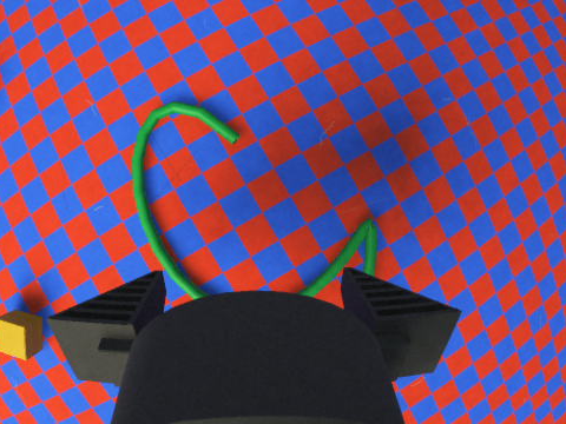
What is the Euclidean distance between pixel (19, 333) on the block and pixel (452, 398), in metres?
approximately 0.267 m
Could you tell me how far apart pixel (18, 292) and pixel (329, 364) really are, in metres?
approximately 0.203 m
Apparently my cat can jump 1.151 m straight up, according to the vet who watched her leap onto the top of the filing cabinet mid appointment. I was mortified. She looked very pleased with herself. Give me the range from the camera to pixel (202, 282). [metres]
approximately 0.191 m
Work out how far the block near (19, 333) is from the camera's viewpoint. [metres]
approximately 0.161 m
